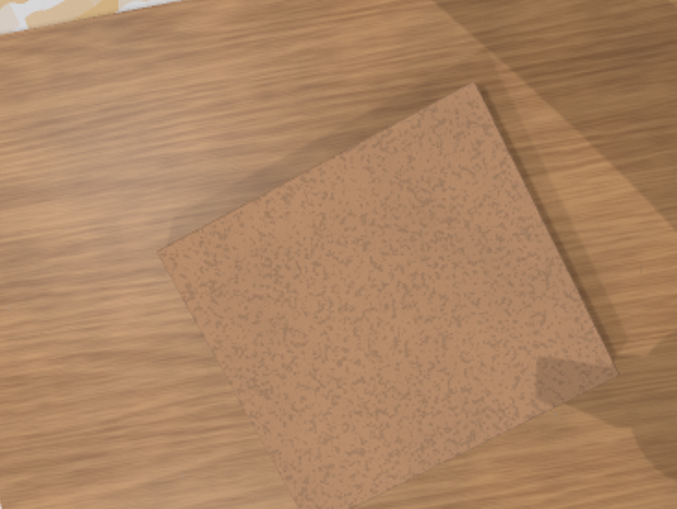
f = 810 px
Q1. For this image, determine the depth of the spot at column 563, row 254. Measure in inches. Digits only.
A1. 16.8

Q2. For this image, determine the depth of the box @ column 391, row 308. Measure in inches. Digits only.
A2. 16.2

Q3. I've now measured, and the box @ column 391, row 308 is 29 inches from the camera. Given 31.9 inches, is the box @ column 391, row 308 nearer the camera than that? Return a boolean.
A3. true

